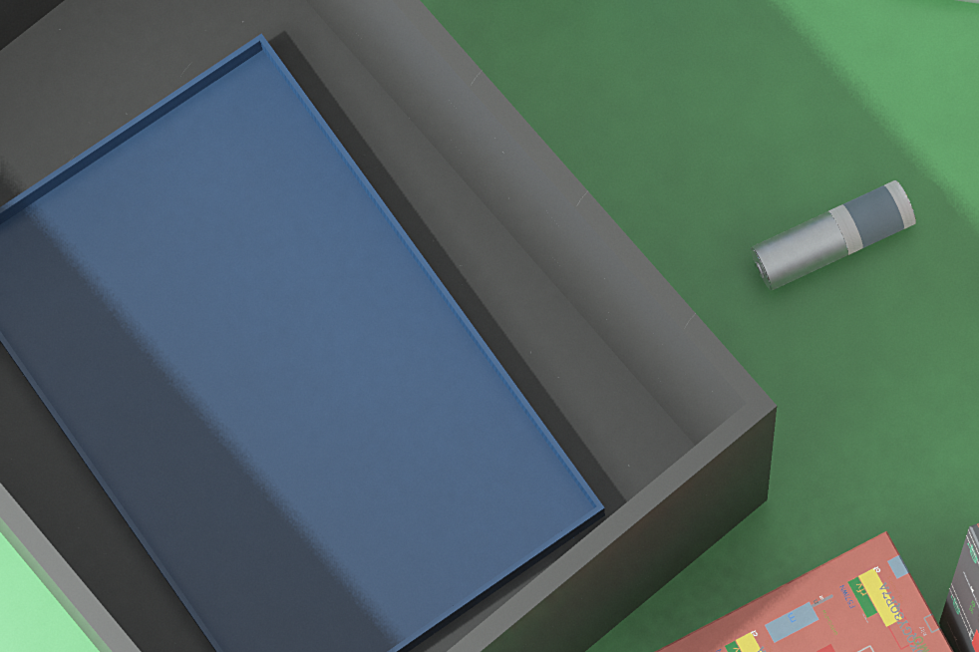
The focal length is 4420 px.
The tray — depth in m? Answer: 1.91
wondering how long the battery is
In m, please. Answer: 0.07
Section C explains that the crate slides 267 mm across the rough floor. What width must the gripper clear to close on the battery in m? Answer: 0.02
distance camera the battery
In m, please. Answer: 1.91
